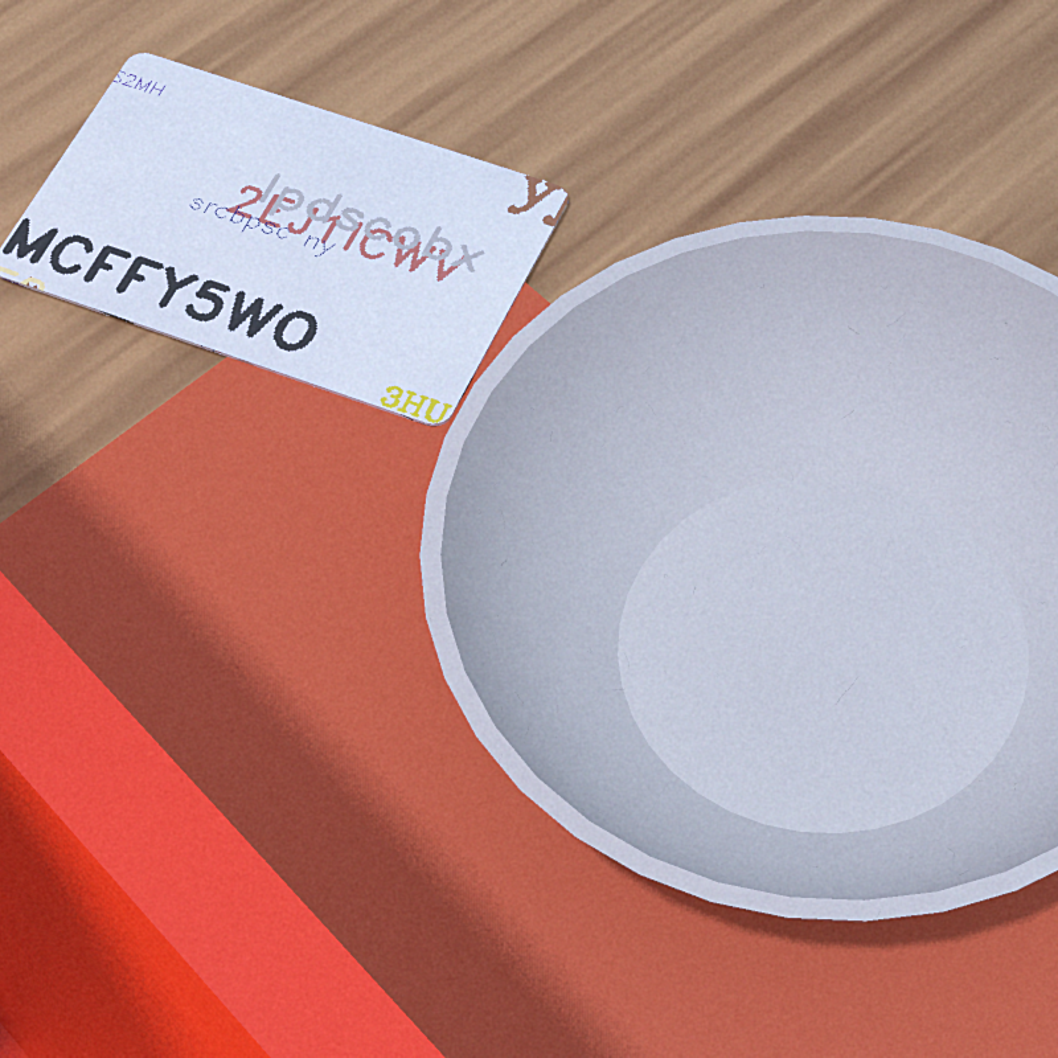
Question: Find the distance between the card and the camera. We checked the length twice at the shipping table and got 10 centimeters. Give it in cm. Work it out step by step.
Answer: Real size = 10.0 cm (given)
Endpoints: (62, 157), (508, 311)
Size in the image = sqrt((508 - 62)**2 + (311 - 157)**2) = 472 px
Focal length ~ 2800 px
Distance = focal length * real size / size in the image = 2800 * 10.0 / 472 = 59.3 cm
